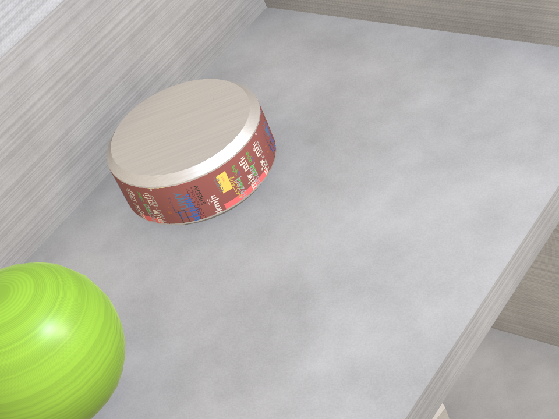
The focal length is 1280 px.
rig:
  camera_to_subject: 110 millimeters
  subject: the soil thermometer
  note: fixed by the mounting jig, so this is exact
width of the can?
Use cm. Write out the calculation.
Distance from the camera ≈ 65.9 cm
Opposite edges: (120, 188), (264, 116)
Size in pixels = √((264 - 120)² + (188 - 116)²) = 161 px
Physical size = distance from the camera × size in pixels / focal length = 65.9 × 161 / 1280 = 8.3 cm
